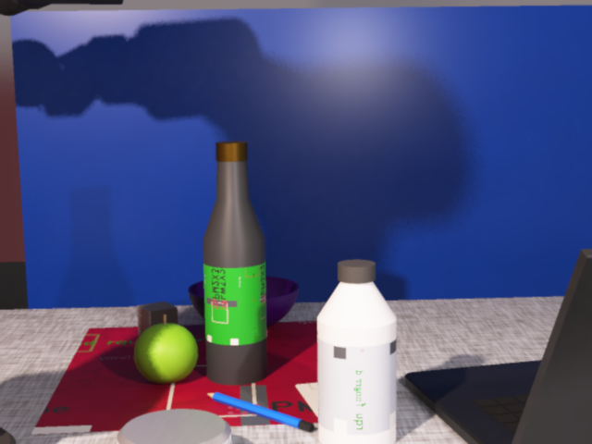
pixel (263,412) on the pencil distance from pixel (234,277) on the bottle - 136 mm
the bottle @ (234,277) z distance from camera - 875 mm
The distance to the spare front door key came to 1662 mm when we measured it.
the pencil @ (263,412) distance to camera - 805 mm
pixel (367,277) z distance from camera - 727 mm
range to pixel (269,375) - 921 mm
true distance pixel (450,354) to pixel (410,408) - 167 mm
